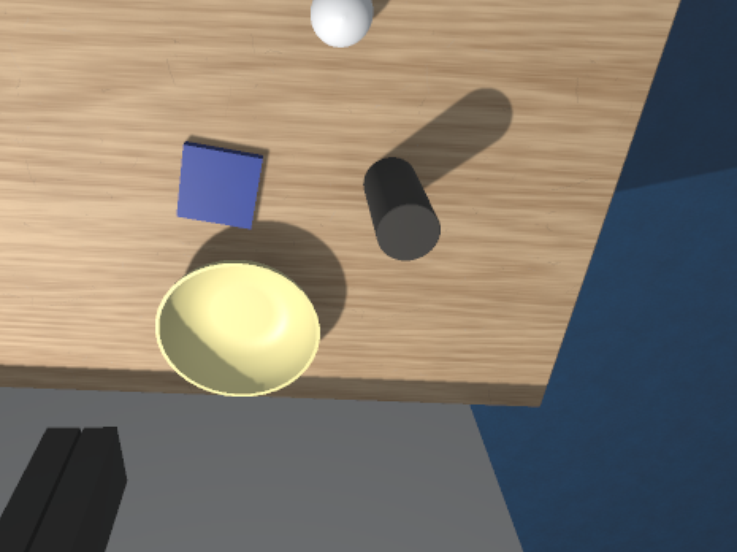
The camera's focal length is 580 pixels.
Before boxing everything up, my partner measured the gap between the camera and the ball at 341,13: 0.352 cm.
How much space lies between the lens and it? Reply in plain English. I think there's been a mix-up: it looks like 0.352 metres, not 0.352 cm.
